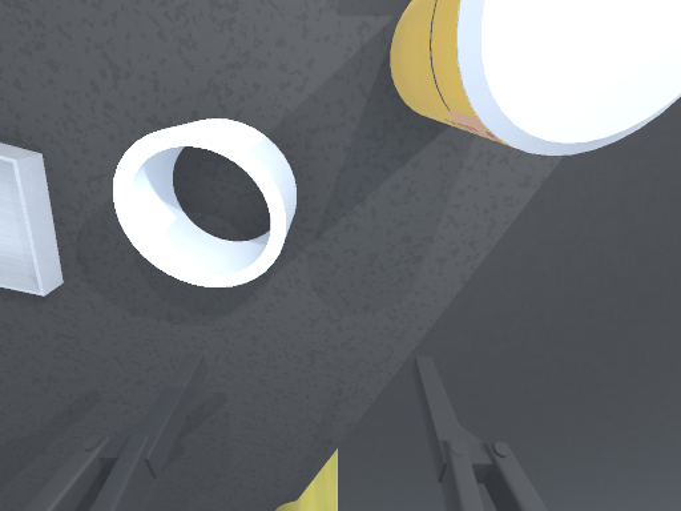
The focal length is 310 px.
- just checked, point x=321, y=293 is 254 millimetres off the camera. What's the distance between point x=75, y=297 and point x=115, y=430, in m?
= 0.184
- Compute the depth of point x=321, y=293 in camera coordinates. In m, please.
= 0.254
